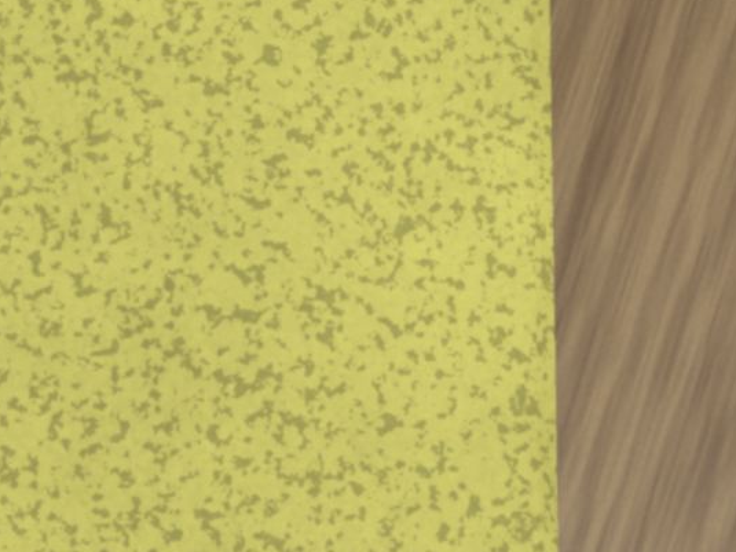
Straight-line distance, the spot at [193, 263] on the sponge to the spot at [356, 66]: 2.5 cm.
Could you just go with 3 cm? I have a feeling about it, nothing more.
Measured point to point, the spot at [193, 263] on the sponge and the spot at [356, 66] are 2.5 cm apart.
